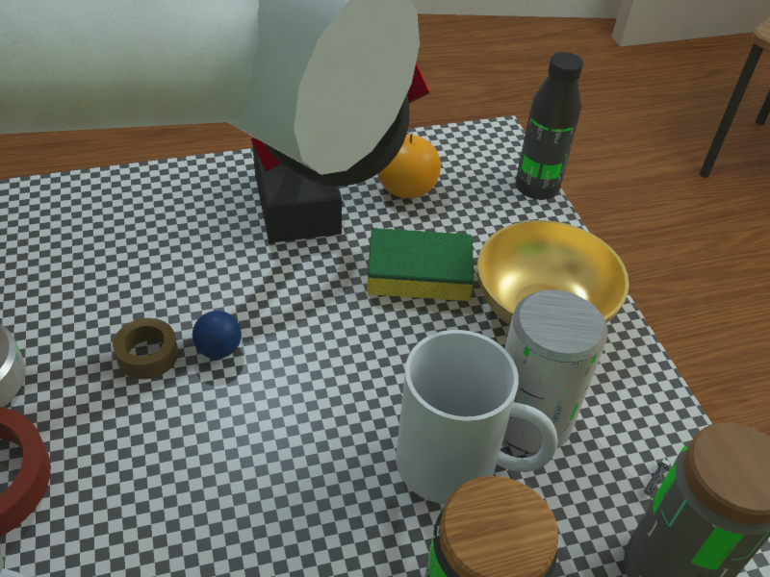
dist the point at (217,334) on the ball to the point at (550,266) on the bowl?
31.2 cm
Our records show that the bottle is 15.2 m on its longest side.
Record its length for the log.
That 15.2 m doesn't fit this picture. I'd estimate 15.2 cm.
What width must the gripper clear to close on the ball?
3.8 cm
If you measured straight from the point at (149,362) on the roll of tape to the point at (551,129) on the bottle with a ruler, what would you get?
42.4 cm
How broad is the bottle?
4.5 cm
